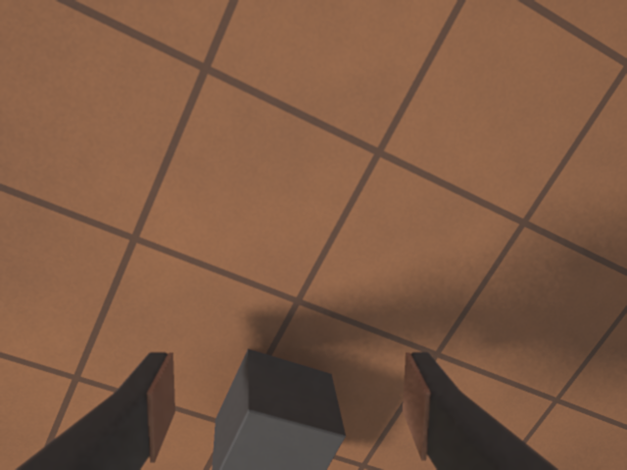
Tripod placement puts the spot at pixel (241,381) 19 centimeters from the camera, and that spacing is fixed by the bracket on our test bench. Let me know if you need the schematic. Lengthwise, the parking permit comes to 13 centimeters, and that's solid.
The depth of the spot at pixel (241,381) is 19 centimeters.
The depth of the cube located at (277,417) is 17 centimeters.
